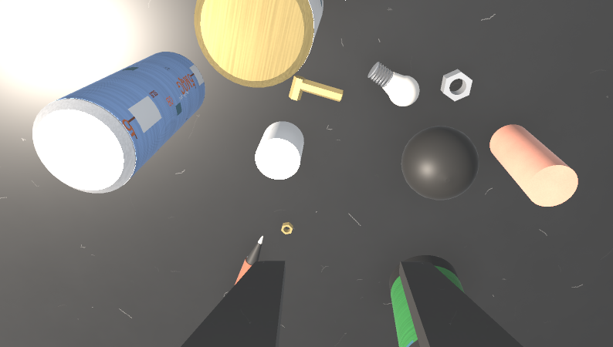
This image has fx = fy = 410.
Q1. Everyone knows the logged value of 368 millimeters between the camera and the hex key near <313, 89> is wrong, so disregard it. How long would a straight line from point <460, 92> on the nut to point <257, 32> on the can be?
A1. Between point <460, 92> on the nut and point <257, 32> on the can, the distance is 191 millimeters.

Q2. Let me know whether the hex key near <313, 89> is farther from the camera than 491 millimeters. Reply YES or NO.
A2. NO

